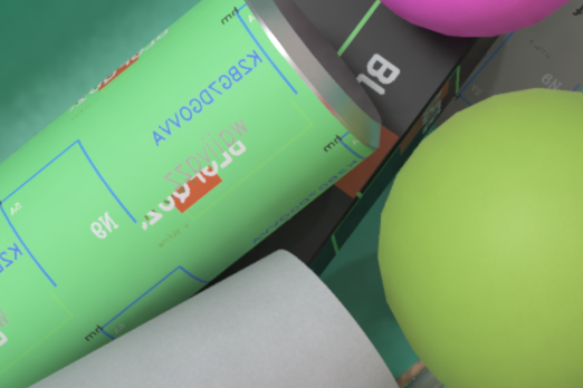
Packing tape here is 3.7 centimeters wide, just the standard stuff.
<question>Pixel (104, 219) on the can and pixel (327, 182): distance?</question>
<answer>The 3D distance between pixel (104, 219) on the can and pixel (327, 182) comes to 5.3 centimeters.</answer>
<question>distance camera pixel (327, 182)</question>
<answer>Along the camera's viewing axis, pixel (327, 182) is 63.9 centimeters out.</answer>
